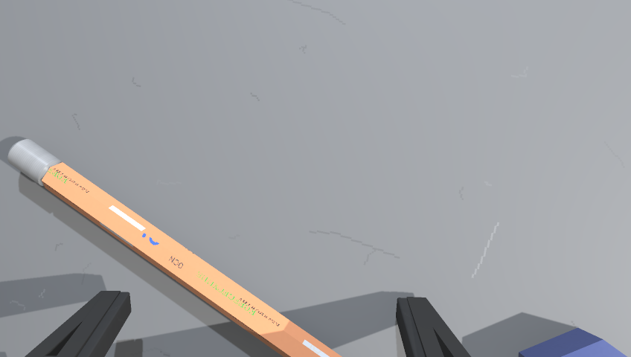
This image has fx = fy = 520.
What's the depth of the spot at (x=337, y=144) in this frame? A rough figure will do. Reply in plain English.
Seen from the camera, the spot at (x=337, y=144) lies at a depth of 13 centimeters.

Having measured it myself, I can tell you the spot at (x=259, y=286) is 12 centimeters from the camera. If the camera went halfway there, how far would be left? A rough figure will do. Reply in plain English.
That comes to 6 centimeters.

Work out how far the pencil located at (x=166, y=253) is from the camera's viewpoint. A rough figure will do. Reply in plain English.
In camera coordinates, the pencil located at (x=166, y=253) has a depth of 12 centimeters.

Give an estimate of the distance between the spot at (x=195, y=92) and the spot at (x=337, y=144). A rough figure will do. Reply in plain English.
The direct distance between the spot at (x=195, y=92) and the spot at (x=337, y=144) works out to 4 centimeters.

